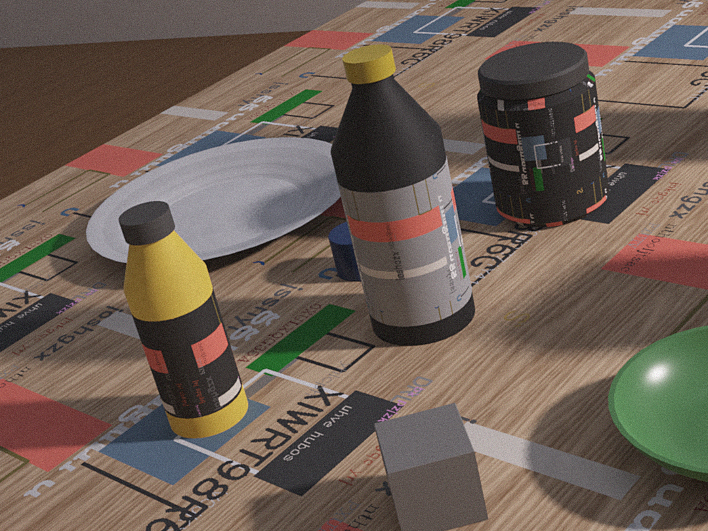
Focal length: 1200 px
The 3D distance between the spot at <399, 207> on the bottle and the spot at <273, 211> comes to 28.3 cm.
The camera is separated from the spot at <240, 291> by 88.6 cm.
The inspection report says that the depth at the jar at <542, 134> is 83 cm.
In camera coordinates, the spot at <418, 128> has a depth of 71.5 cm.
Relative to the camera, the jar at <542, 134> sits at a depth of 83 cm.
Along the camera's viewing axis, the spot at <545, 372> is 71.2 cm out.
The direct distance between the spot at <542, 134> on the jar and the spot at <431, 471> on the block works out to 32.1 cm.
